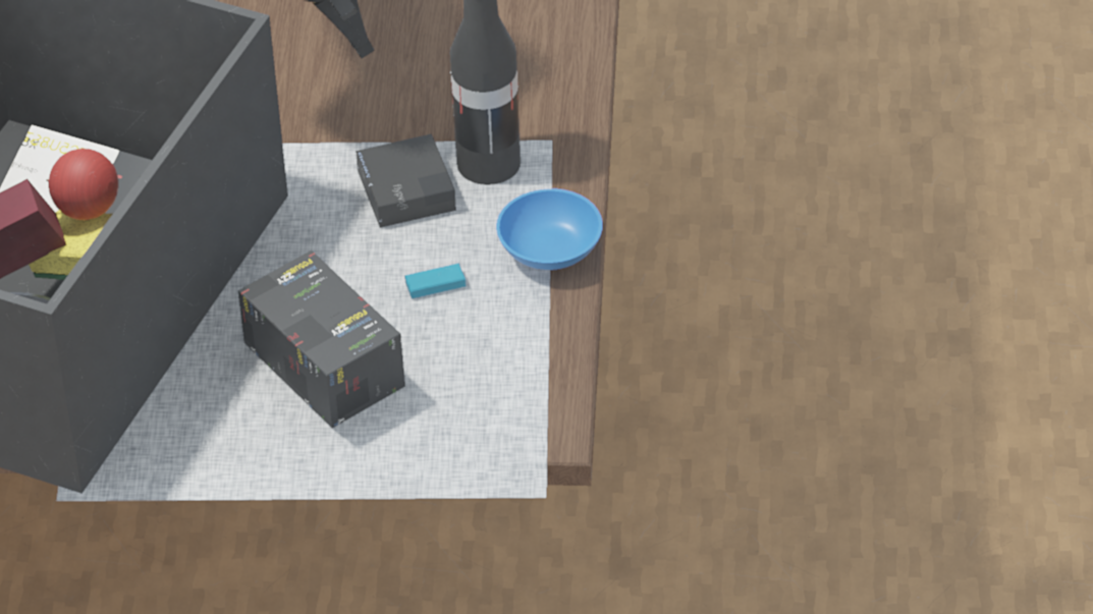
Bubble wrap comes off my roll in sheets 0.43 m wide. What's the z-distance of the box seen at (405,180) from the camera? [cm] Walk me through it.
True size ≈ 7.7 cm
Opposite edges: (365, 189), (446, 171)
Size in pixels = √((446 - 365)² + (189 - 171)²) = 83 px
Focal length ≈ 3790 px
Depth = focal length × true size / size in pixels = 3790 × 7.7 / 83 = 351.6 cm
